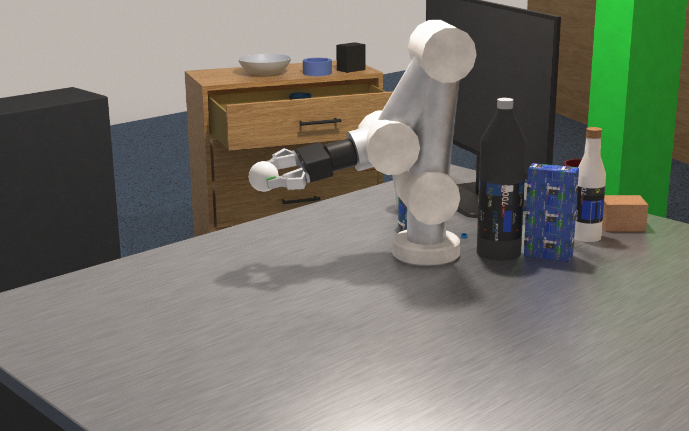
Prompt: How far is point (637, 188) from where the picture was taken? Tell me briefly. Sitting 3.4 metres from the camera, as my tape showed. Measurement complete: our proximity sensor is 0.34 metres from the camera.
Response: The distance from the camera to point (637, 188) is 3.4 metres.

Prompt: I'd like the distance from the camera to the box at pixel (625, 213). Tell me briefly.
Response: Seen from the camera, the box at pixel (625, 213) lies at a depth of 2.16 metres.

